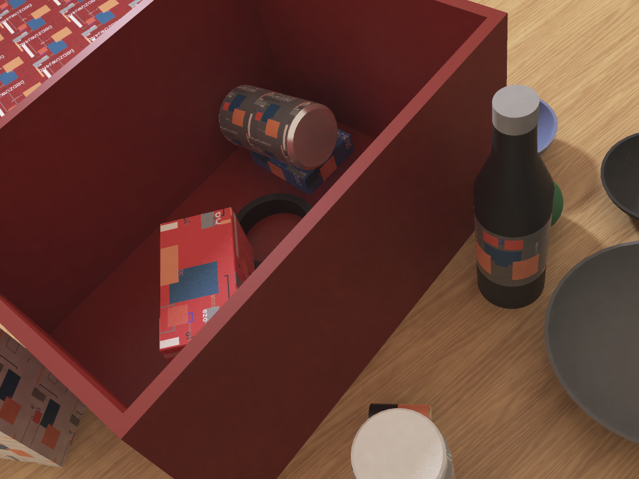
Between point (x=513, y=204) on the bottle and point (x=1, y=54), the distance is 210 cm.
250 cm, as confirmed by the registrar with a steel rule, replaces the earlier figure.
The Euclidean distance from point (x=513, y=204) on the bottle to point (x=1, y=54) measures 250 cm.
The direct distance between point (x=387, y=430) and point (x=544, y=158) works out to 46 cm.
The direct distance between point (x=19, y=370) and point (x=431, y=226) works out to 43 cm.
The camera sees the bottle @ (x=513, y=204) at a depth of 60 cm.
